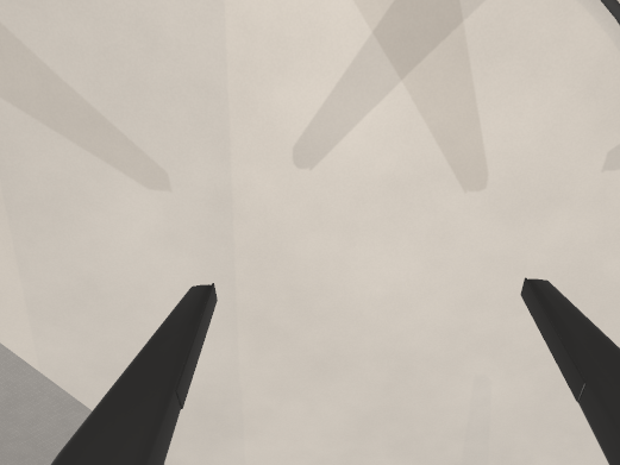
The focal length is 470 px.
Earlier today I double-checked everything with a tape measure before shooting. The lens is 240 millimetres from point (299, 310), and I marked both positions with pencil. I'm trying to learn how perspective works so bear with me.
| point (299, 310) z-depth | 240 millimetres |
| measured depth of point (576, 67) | 171 millimetres |
